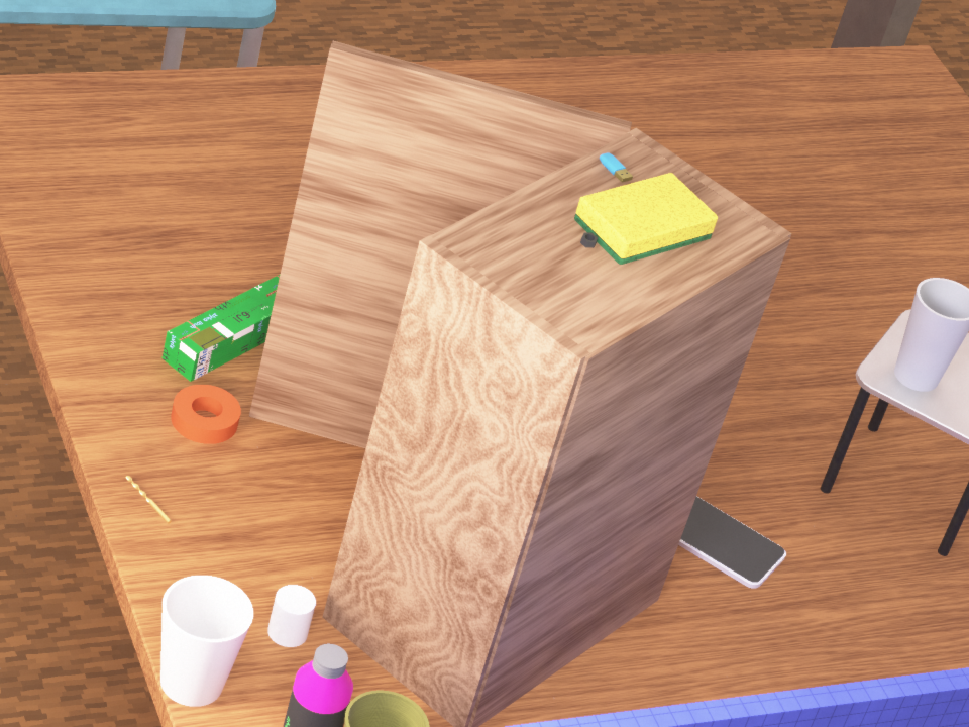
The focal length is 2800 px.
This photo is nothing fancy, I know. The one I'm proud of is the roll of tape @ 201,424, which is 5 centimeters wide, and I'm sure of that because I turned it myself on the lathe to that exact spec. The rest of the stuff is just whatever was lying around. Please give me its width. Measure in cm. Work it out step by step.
Actual size ≈ 5.0 cm (given)
So the width is 5.0 cm.
